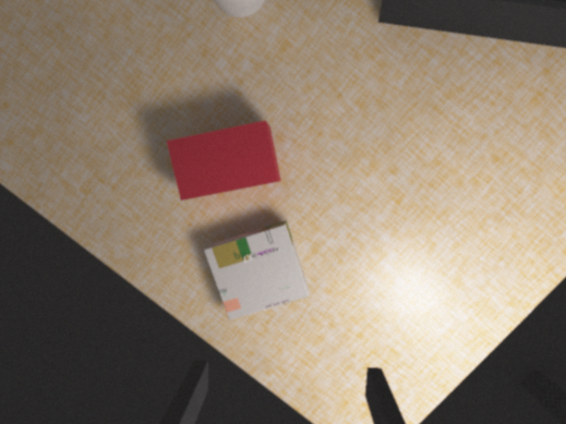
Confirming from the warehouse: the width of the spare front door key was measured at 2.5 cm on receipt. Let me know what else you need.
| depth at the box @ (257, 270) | 29 cm |
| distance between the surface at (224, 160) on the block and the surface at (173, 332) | 124 cm |
